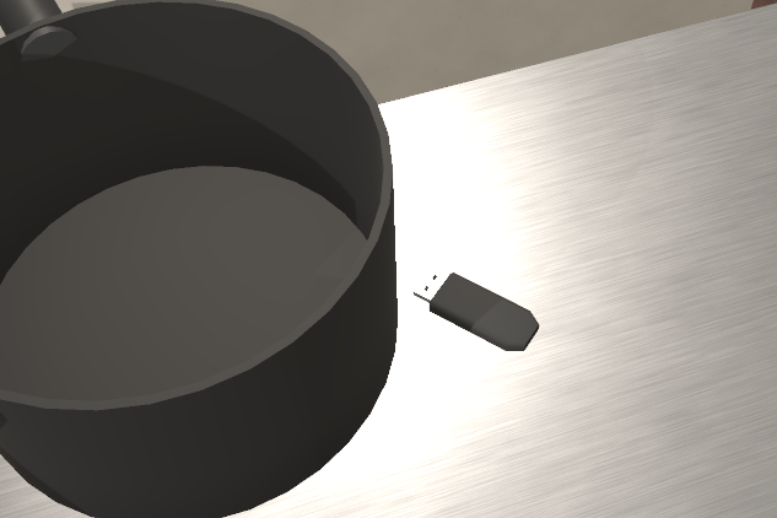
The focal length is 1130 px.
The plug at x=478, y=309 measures 1.9 cm across.
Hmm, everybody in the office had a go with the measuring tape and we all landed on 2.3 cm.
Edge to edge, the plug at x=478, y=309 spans 2.3 cm.
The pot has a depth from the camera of 55.7 cm.
